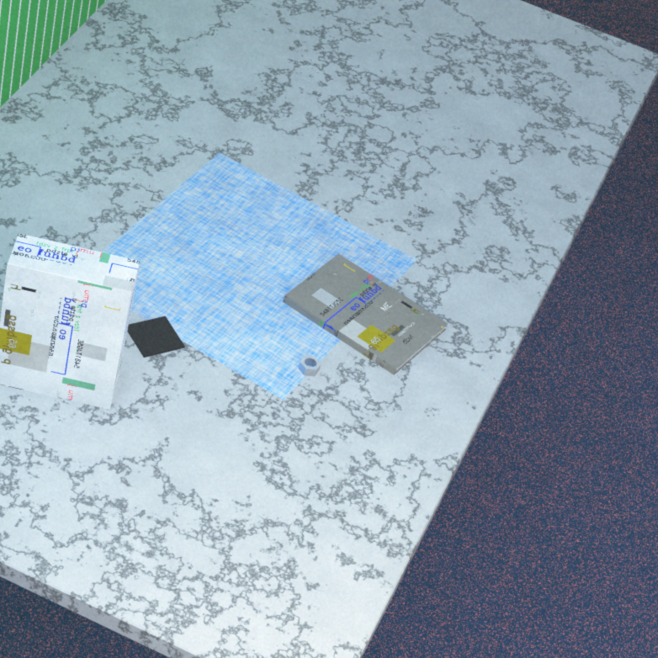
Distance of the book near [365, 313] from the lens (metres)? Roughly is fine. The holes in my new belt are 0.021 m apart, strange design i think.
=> 2.7
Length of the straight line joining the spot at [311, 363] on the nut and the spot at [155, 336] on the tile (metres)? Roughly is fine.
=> 0.2
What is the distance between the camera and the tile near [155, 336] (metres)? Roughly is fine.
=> 2.6
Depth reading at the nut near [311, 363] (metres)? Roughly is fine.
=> 2.7
